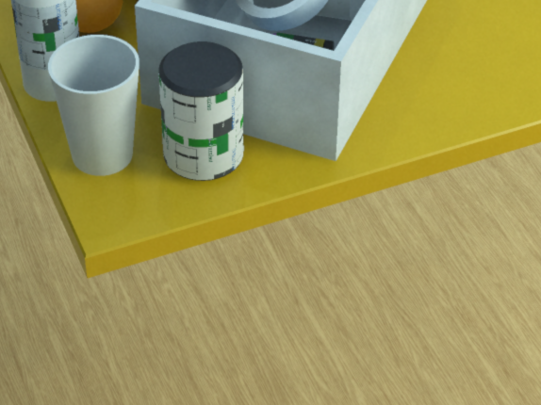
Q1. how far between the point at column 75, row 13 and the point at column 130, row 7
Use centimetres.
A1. 15 centimeters

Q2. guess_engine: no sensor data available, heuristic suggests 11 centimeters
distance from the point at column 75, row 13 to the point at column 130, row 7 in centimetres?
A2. 15 centimeters

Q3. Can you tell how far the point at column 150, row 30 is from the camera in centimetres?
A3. 133 centimeters

